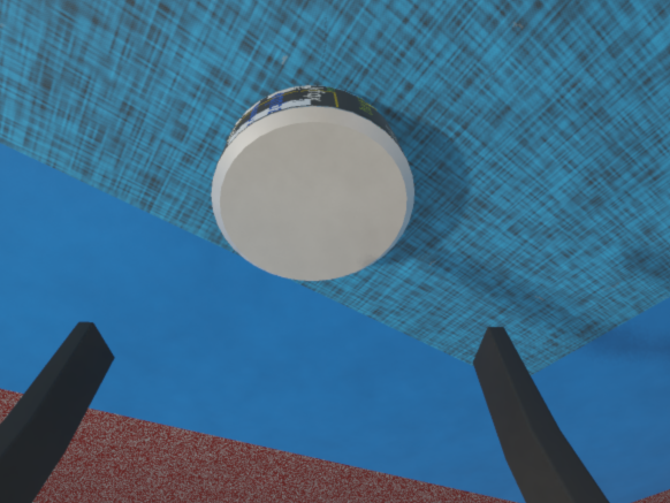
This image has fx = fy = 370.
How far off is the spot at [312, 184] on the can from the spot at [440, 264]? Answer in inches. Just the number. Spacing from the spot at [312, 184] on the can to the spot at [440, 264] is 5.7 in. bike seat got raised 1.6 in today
5.7
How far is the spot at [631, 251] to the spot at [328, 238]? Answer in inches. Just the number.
9.6
